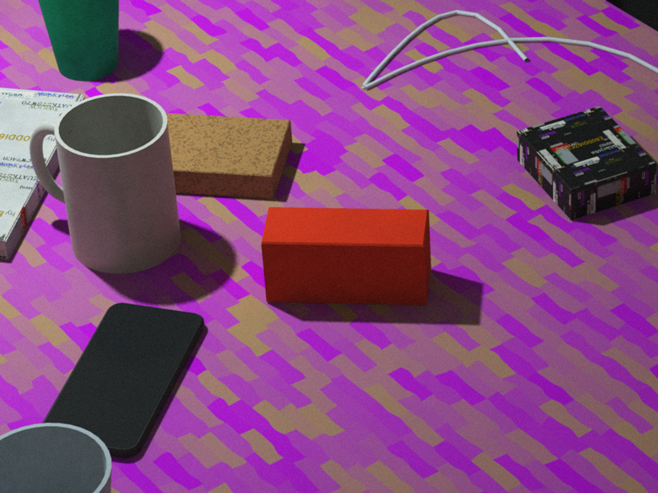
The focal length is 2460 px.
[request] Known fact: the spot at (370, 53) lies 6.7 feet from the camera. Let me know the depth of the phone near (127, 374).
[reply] 5.6 feet
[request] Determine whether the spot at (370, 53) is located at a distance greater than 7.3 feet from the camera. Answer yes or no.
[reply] no
